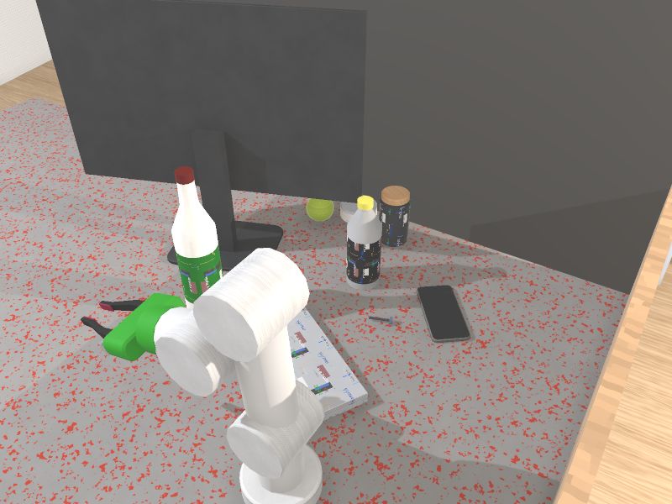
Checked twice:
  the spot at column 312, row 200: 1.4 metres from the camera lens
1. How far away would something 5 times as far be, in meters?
7 metres
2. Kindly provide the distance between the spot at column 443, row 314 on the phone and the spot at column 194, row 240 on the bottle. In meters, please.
About 0.478 metres
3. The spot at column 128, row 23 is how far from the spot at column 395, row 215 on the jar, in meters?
About 0.621 metres
